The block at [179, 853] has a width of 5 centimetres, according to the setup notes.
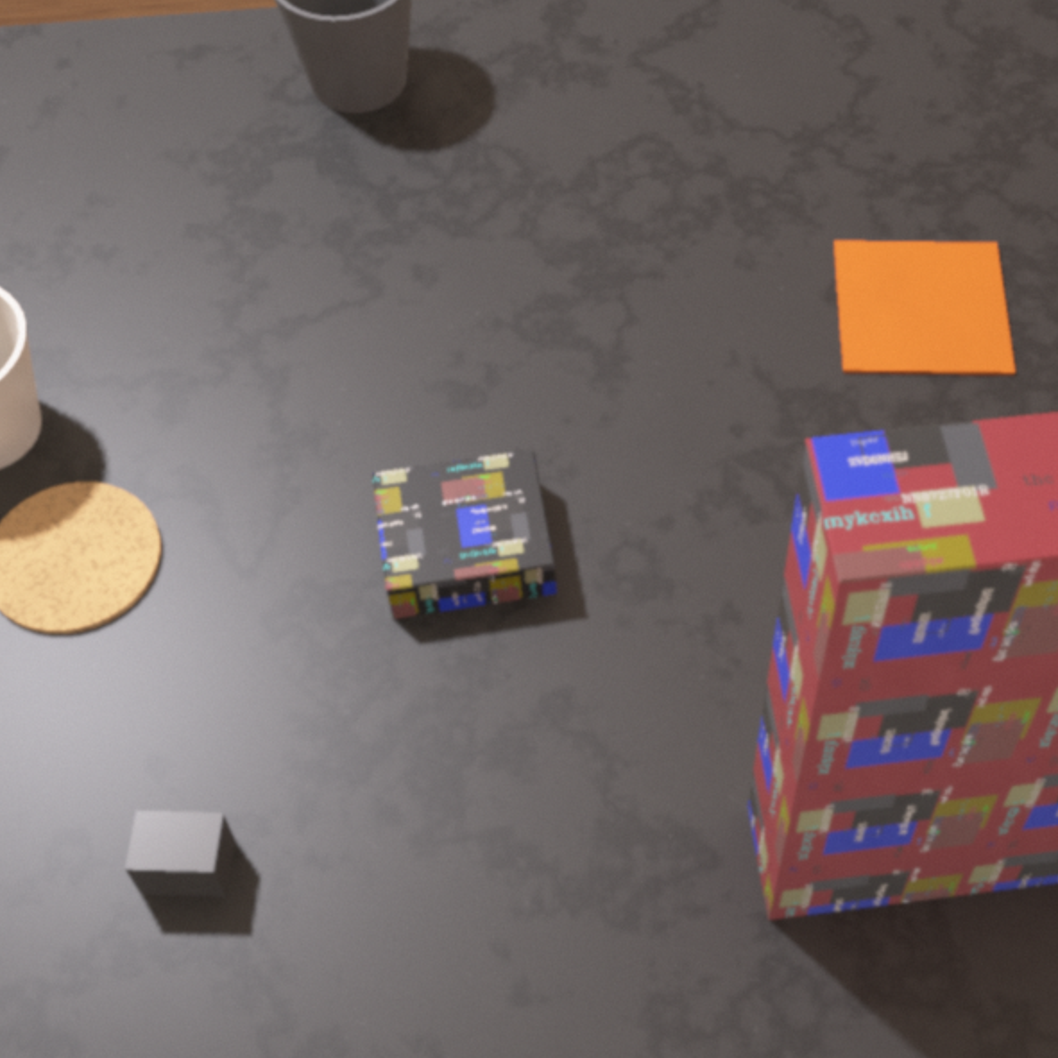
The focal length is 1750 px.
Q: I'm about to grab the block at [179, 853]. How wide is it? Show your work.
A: True size = 5.0 cm (from the question)
There's nothing to calculate: the width is 5.0 cm.
